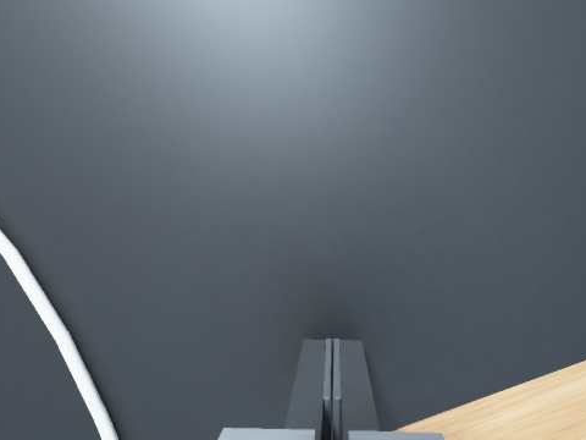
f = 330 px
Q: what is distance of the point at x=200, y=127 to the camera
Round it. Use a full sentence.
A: The distance between the lens and the point at x=200, y=127 is 11 cm.
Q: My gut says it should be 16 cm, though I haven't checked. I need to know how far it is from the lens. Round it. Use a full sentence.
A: The depth of the point at x=200, y=127 is 11 cm.
